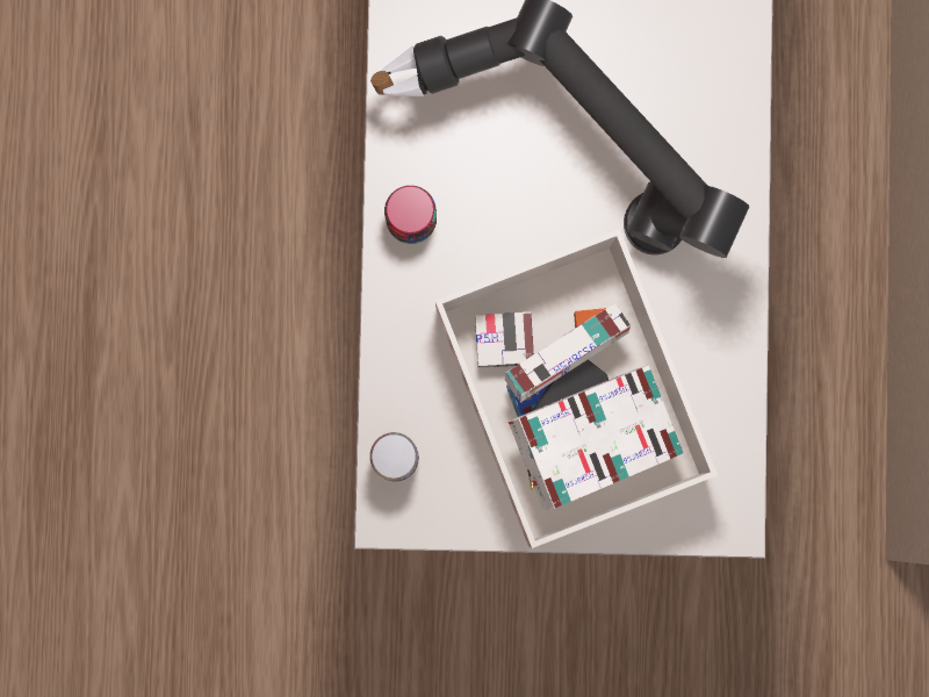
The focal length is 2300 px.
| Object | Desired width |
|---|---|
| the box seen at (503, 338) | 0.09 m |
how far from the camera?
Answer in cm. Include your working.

Actual size ~ 8.7 cm
Edges: (476, 341), (532, 338)
Size in the image = sqrt((532 - 476)**2 + (341 - 338)**2) = 56 px
Distance from the camera = focal length * actual size / size in the image = 2300 * 8.7 / 56 = 357.3 cm
